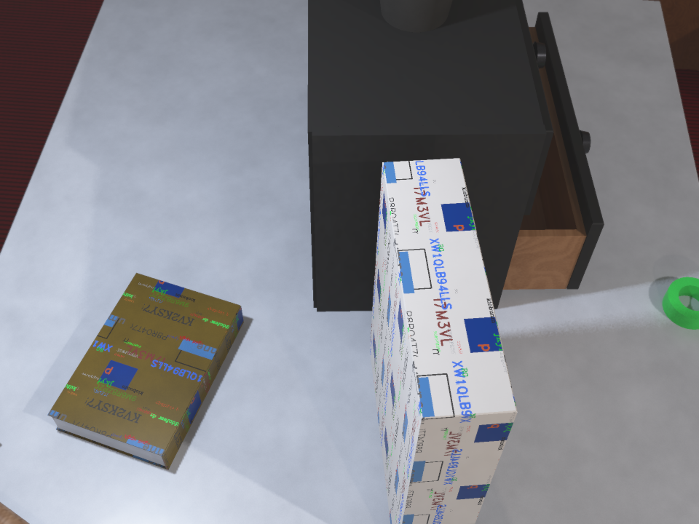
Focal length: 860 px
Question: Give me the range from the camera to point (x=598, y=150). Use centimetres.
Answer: 104.2 centimetres

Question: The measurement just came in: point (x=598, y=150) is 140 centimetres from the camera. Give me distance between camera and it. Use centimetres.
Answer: 140 centimetres

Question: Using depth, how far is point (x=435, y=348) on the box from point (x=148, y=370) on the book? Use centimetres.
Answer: 49.1 centimetres

